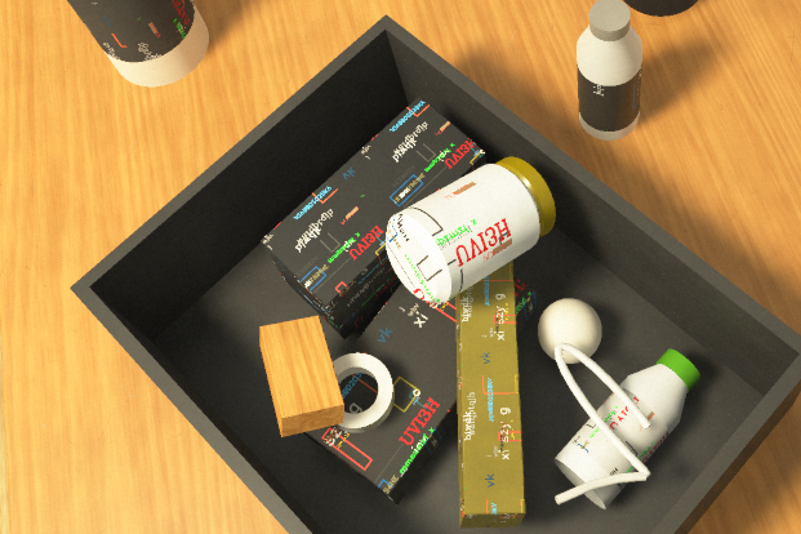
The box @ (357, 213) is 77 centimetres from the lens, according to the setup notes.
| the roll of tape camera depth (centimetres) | 74 |
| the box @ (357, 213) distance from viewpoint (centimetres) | 77 |
